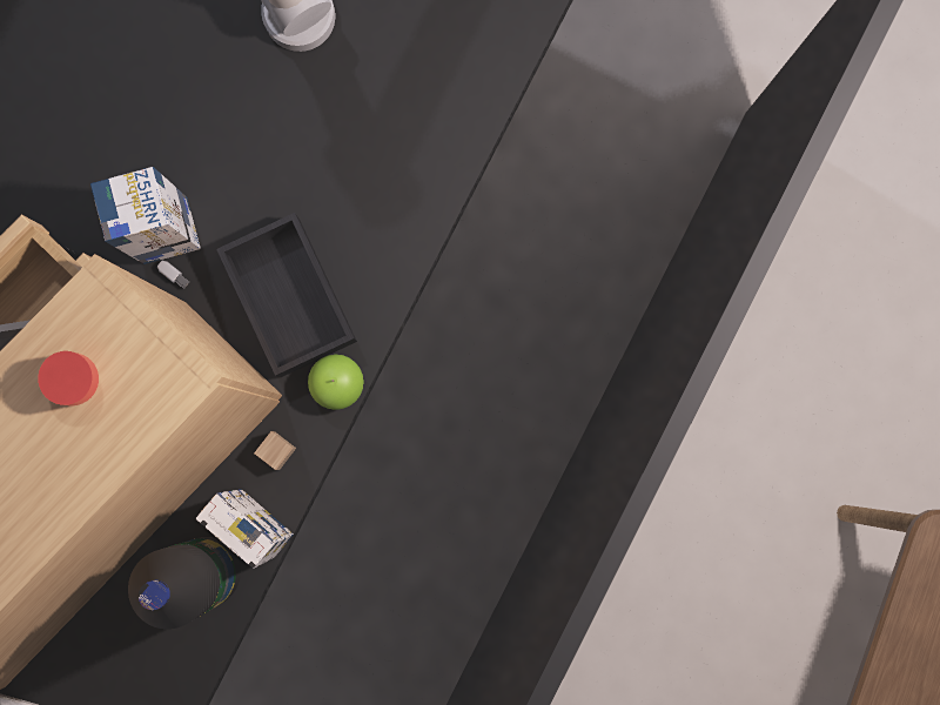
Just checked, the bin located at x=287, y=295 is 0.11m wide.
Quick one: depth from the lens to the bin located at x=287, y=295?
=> About 1.88m.
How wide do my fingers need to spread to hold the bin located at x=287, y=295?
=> 0.11m.
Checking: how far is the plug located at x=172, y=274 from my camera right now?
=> About 1.88m.
